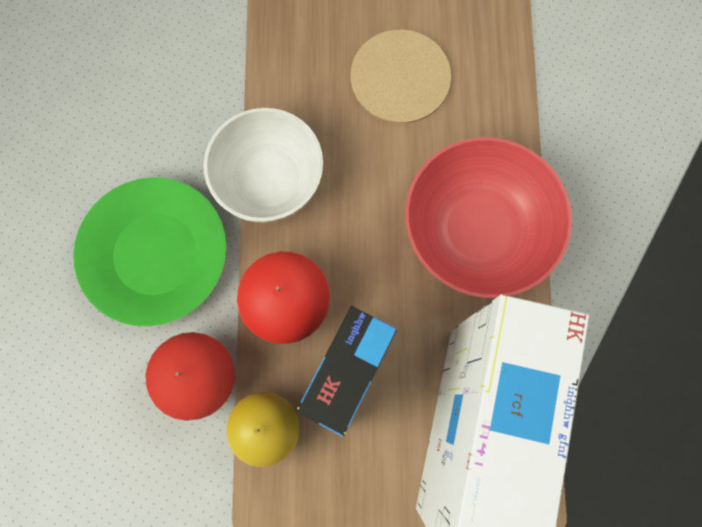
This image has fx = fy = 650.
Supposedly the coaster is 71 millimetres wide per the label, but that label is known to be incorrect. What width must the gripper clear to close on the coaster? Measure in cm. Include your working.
Depth ≈ 65.8 cm
Opposite edges: (351, 76), (450, 76)
Size in the image = 450 - 351 = 99 px
True size = depth × size in the image / focal length = 65.8 × 99 / 650 = 10.0 cm
